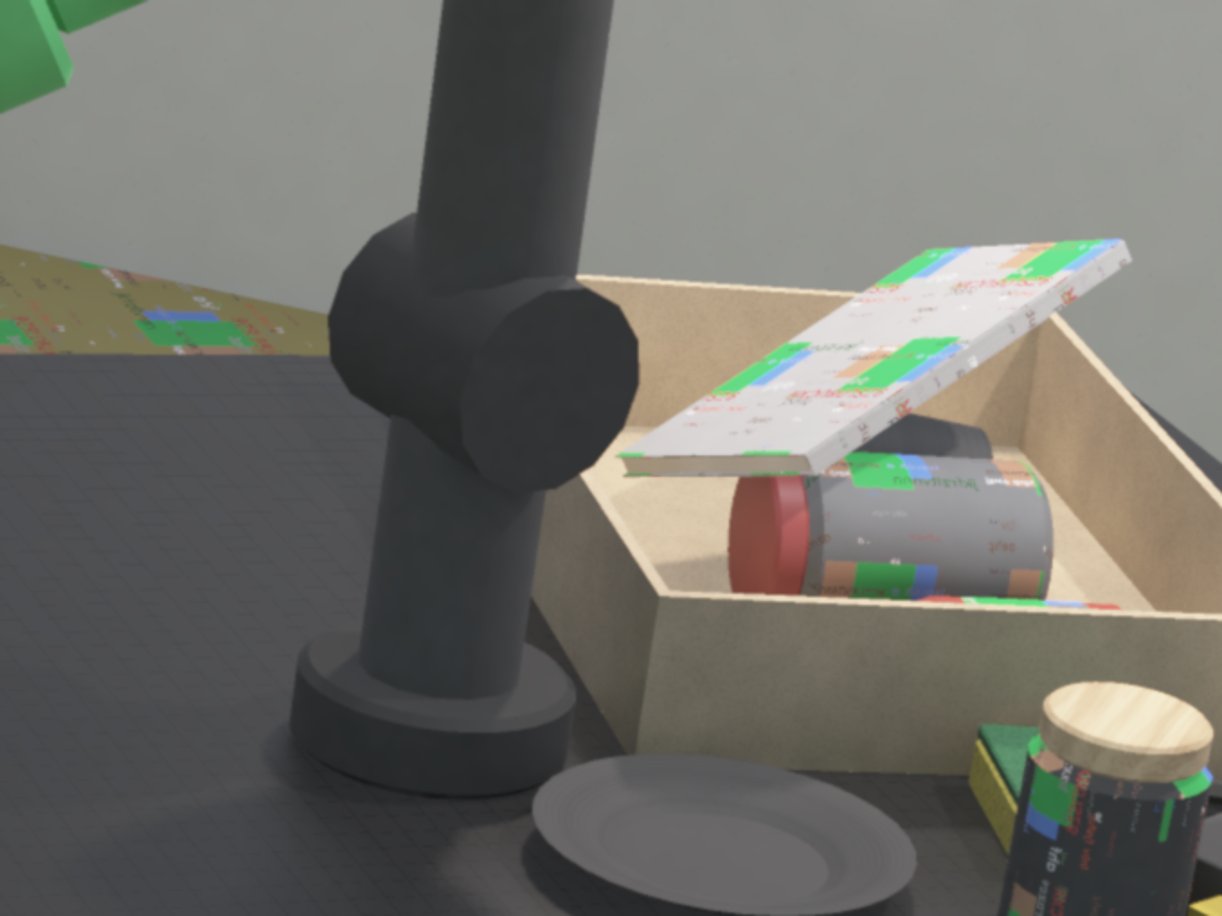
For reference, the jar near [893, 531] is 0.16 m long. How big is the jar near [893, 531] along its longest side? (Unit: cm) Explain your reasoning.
Actual size = 16.0 cm (as stated)
So the length is 16.0 cm.
